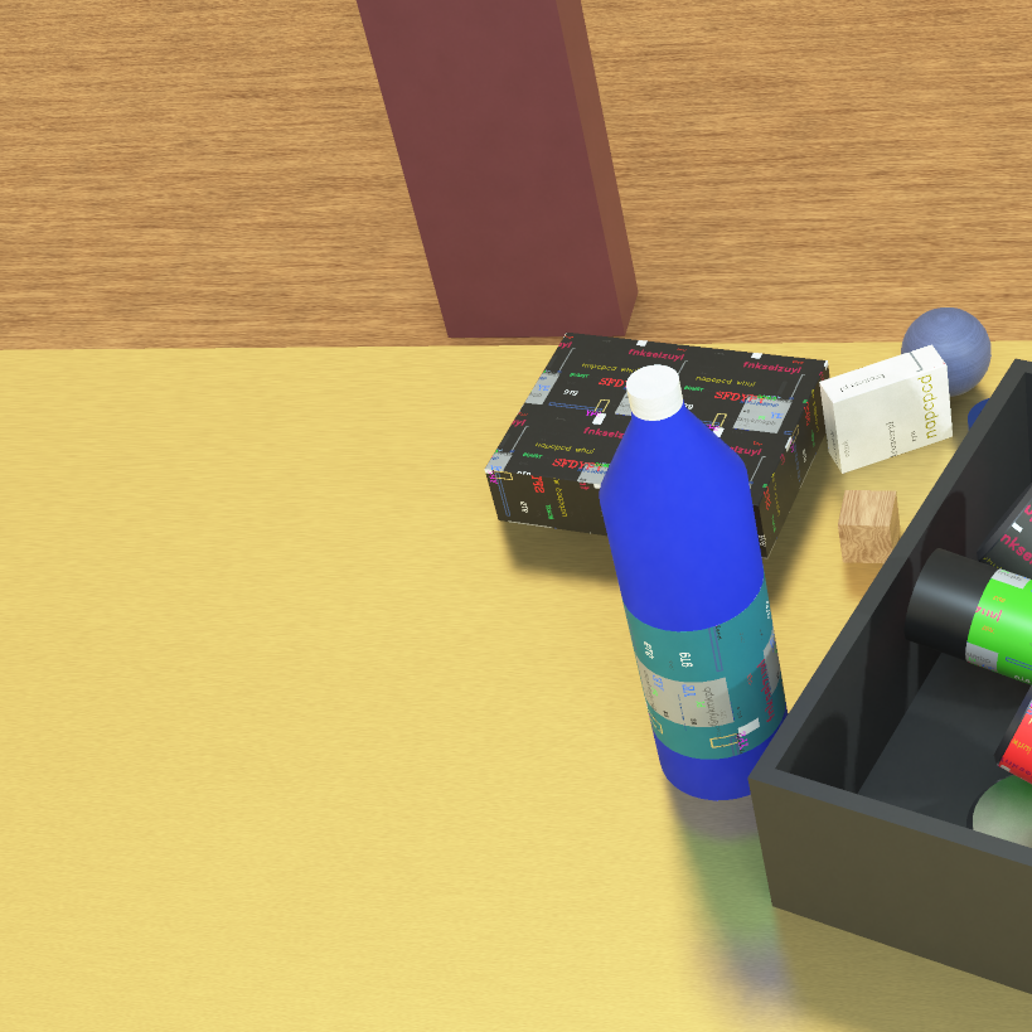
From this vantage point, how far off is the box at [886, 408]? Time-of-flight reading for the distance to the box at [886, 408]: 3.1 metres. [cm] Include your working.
Depth = 310.0 cm (from the question)
There's nothing to calculate: the depth is 310.0 cm.
